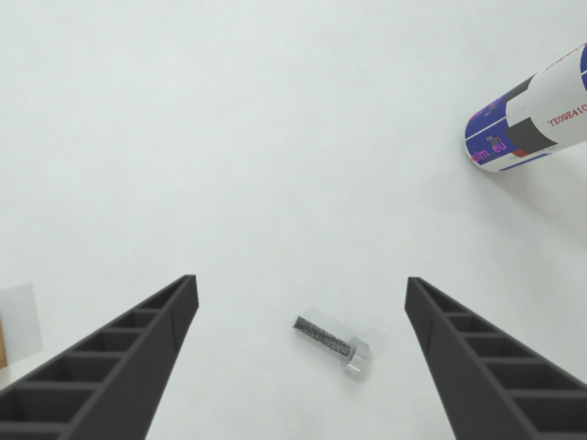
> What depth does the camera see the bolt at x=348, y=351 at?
~0.25 meters
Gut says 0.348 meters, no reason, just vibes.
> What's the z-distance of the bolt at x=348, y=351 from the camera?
~0.25 meters
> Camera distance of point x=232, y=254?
~0.264 meters
